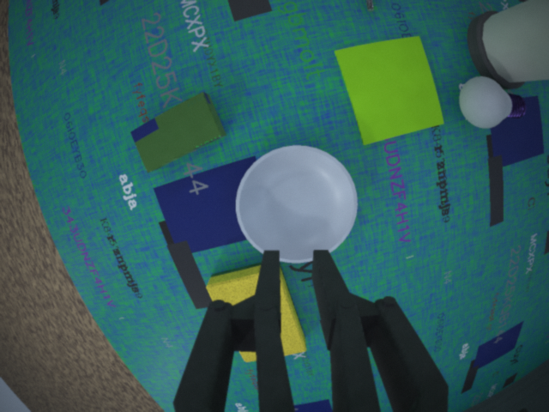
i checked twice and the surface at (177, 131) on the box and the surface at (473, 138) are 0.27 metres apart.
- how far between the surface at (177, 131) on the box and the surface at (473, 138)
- The Euclidean distance from the surface at (177, 131) on the box to the surface at (473, 138) measures 0.27 metres.
